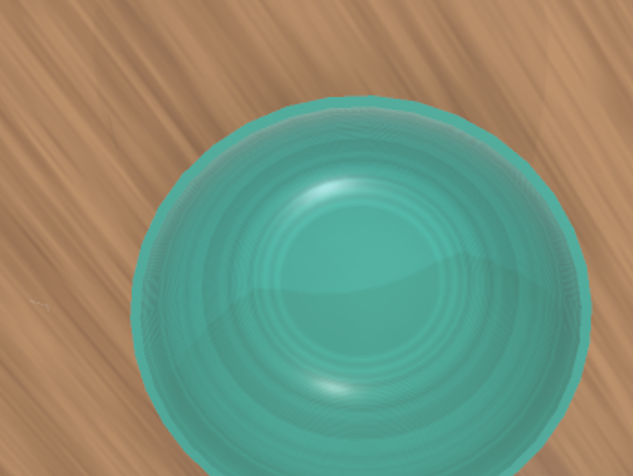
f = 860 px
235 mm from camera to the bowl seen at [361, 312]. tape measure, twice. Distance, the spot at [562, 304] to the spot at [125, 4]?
130 mm
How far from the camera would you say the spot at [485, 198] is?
213 mm
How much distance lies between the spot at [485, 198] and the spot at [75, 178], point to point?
108 mm
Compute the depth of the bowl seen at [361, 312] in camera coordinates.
235 mm
